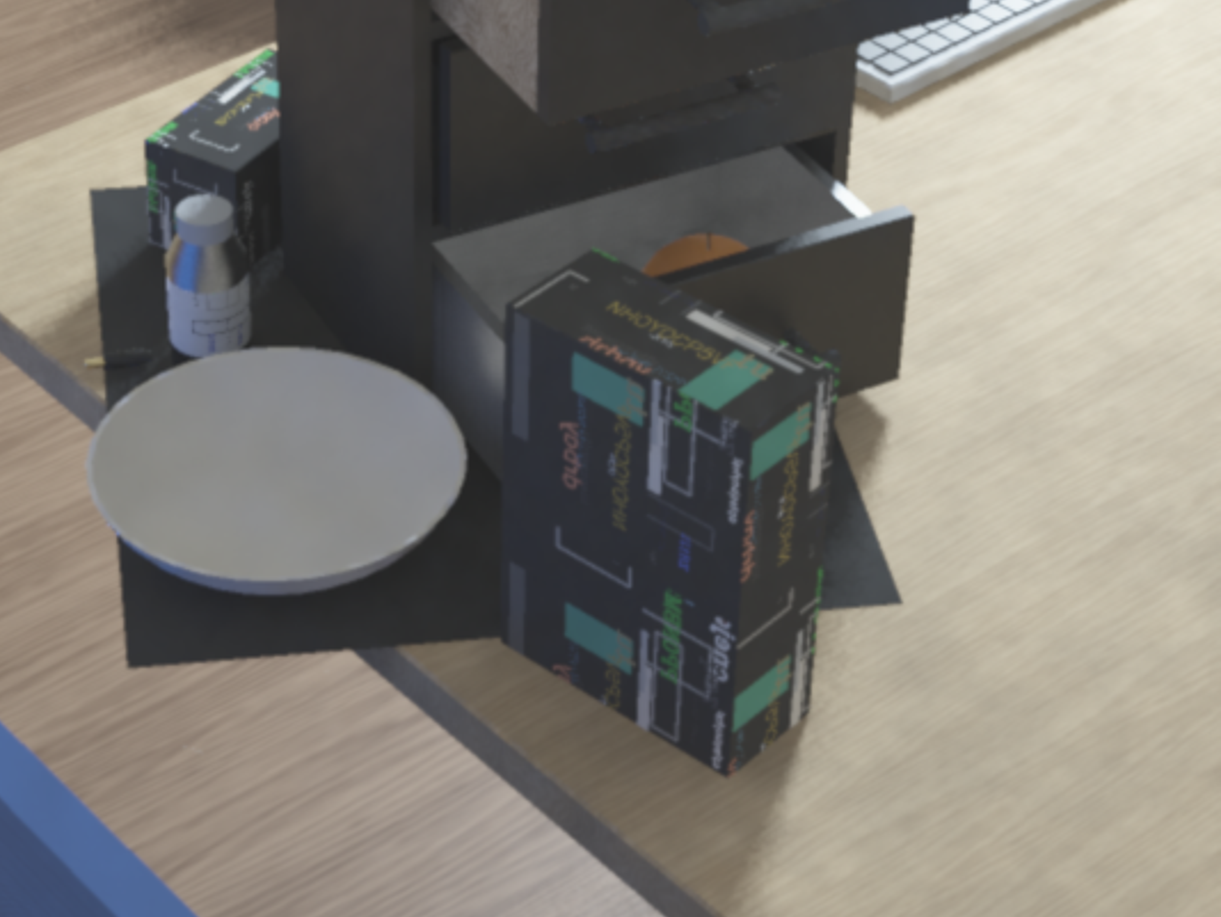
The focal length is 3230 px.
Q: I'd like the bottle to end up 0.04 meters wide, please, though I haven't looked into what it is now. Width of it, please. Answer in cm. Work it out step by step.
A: Depth ≈ 174.2 cm
Edges: (167, 282), (247, 278)
Size in the image = √((247 - 167)² + (282 - 278)²) = 80 px
Actual size = depth × size in the image / focal length = 174.2 × 80 / 3230 = 4.3 cm
